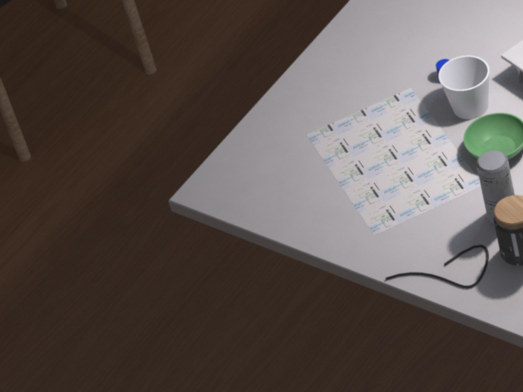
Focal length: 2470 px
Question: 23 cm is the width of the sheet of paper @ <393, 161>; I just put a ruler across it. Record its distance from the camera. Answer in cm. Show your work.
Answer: True size = 23.0 cm, as given
Edge pixels: (346, 192), (441, 128)
Apparent size = sqrt((441 - 346)^2 + (192 - 128)^2) = 115 px
Depth = focal length * true size / apparent size = 2470 * 23.0 / 115 = 494.0 cm
